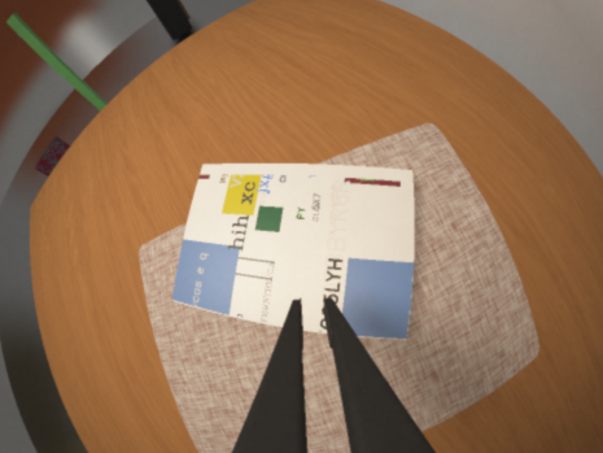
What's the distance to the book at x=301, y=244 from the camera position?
20 cm.
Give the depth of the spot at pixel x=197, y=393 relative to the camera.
19.2 cm.
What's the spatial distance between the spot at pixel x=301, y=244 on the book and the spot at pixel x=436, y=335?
14.1 cm.
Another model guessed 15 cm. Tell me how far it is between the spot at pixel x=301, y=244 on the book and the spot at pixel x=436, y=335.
14.1 cm.
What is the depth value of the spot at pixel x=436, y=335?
17.5 cm.
